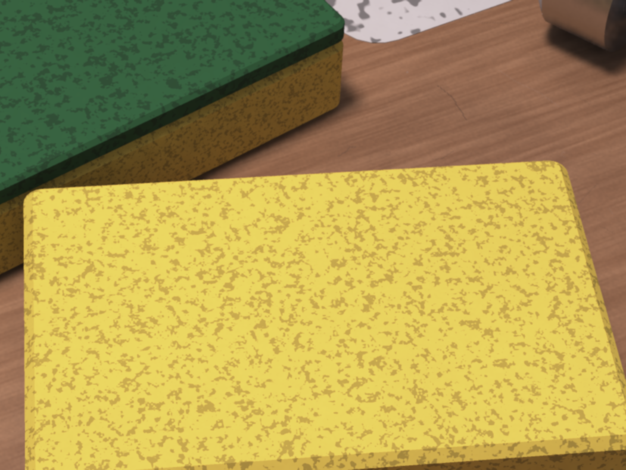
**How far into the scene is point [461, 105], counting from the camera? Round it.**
43 cm

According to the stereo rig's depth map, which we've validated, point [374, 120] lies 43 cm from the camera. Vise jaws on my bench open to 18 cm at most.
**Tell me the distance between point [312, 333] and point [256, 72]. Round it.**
8 cm

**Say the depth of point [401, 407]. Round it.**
34 cm

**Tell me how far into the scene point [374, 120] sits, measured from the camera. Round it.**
43 cm

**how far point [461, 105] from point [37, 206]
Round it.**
12 cm

